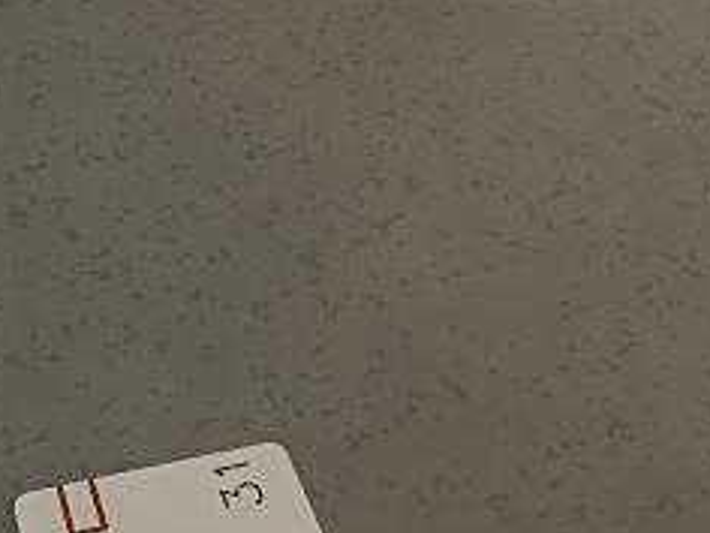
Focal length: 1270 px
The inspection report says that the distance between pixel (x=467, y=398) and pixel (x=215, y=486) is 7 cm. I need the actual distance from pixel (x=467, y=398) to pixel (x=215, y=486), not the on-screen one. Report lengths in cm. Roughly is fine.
7 cm.
